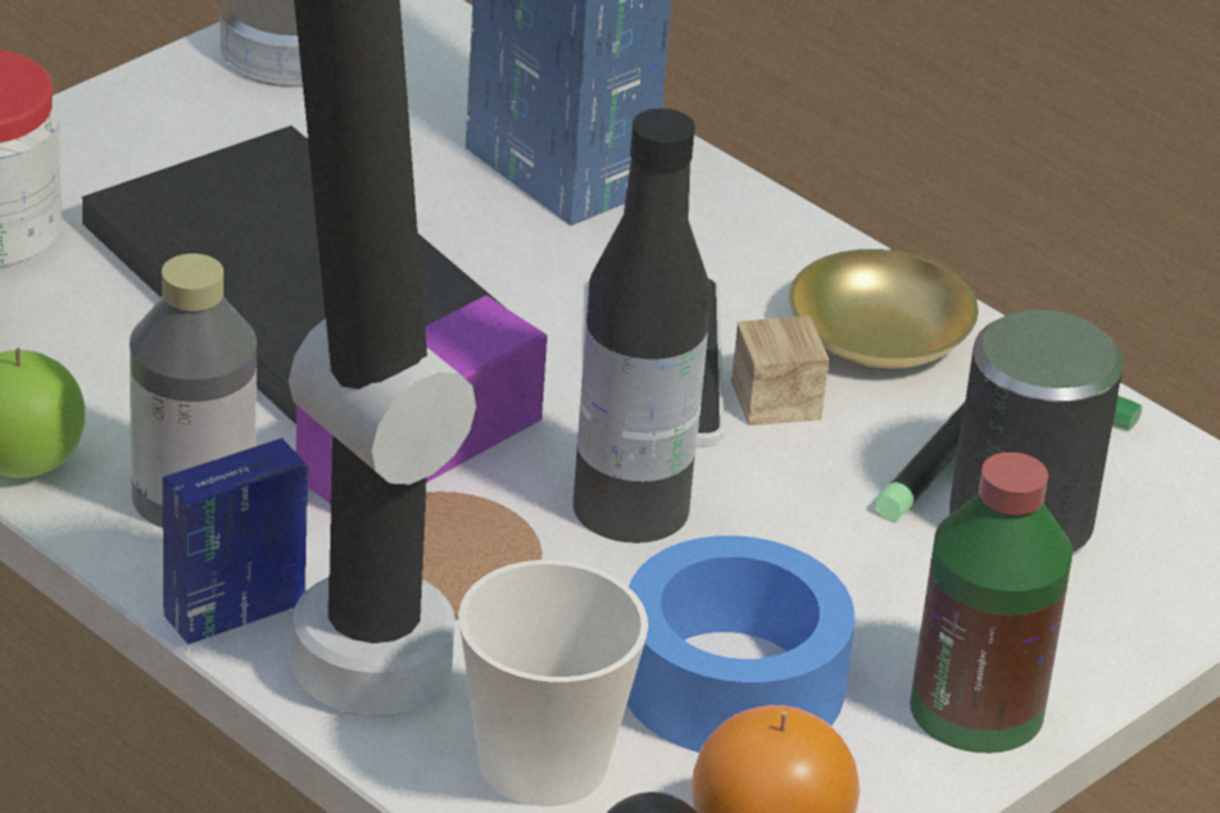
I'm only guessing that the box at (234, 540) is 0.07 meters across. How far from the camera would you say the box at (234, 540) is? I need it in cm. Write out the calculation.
Real span: about 7.2 cm
Edge pixels: (164, 541), (306, 540)
Apparent span = sqrt((306 - 164)^2 + (541 - 540)^2) = 142 px
Focal length: about 3960 px
Depth = focal length * real span / apparent span = 3960 * 7.2 / 142 = 200.8 cm
